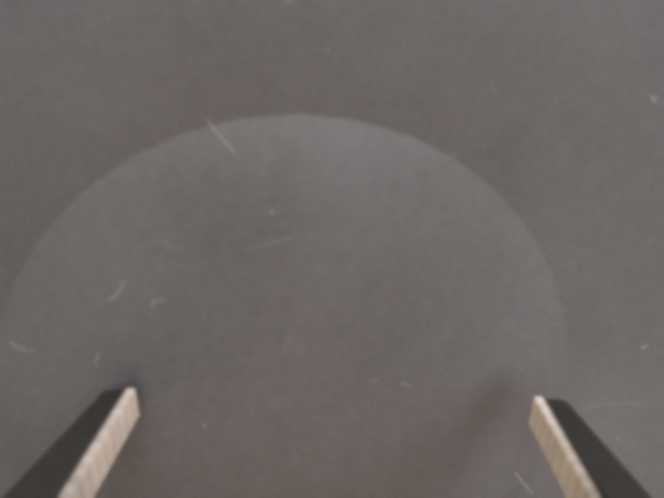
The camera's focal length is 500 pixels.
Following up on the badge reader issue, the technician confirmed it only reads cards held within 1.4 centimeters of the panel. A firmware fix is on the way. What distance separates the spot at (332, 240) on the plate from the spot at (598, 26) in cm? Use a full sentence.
The spot at (332, 240) on the plate and the spot at (598, 26) are 5.5 centimeters apart.
